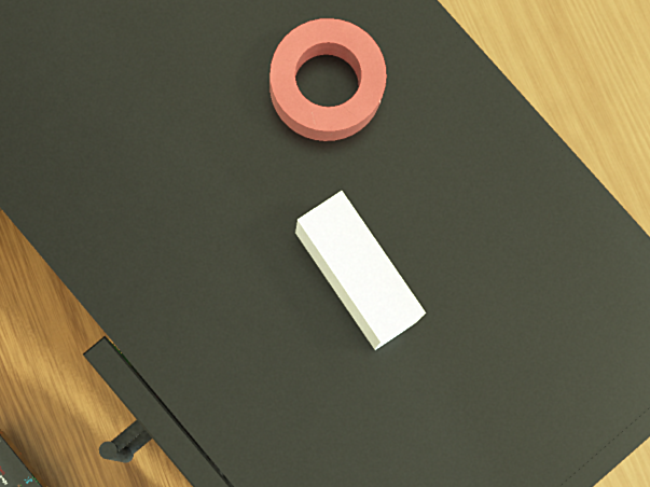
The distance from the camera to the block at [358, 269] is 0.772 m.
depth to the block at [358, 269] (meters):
0.772
